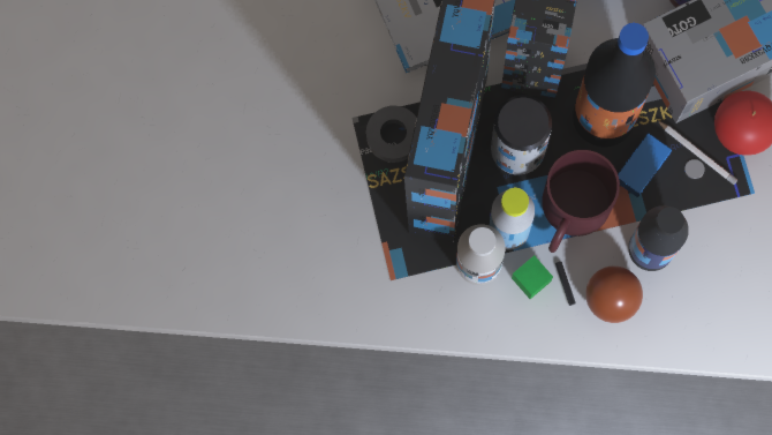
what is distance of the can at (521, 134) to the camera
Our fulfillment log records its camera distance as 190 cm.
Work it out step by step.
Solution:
Distance from the camera = 190.0 cm, as given
So the depth is 190.0 cm.
